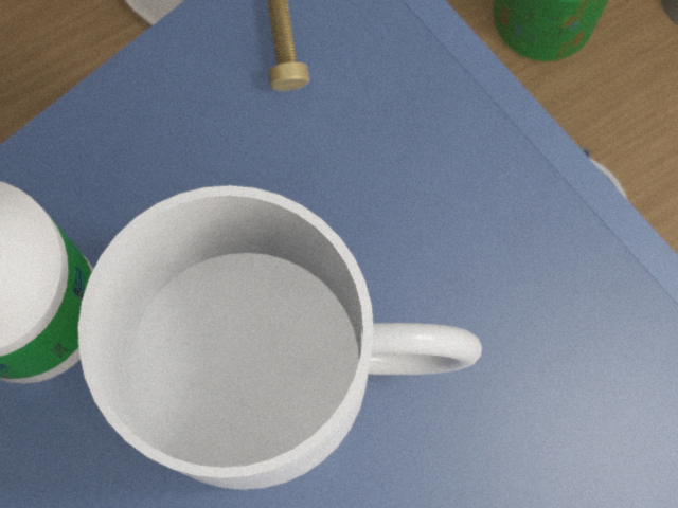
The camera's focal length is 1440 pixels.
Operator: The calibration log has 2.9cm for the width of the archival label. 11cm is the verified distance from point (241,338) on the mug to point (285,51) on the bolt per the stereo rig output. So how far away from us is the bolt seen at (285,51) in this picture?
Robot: 54.4cm
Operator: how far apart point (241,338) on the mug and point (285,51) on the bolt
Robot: 11cm
